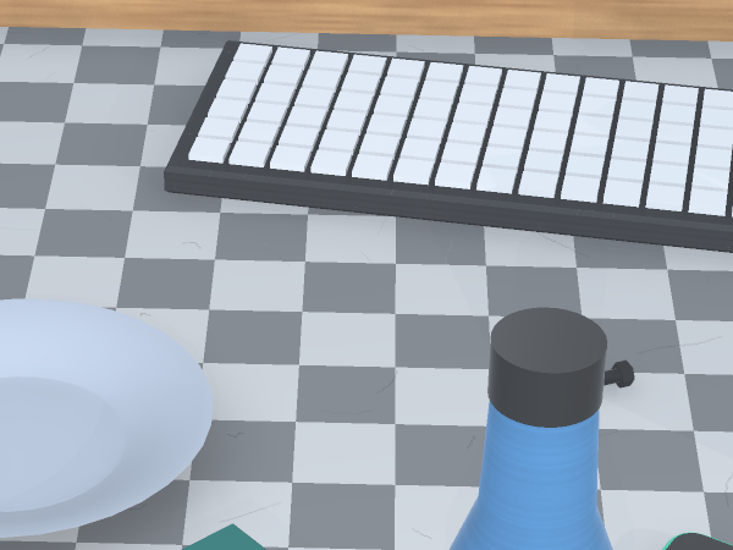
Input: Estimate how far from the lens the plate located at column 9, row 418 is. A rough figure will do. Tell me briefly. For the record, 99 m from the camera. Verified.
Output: Roughly 99 centimeters. The 99 m figure must have the wrong number or unit.
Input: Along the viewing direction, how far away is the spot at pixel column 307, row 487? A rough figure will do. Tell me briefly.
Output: 97 centimeters or so.
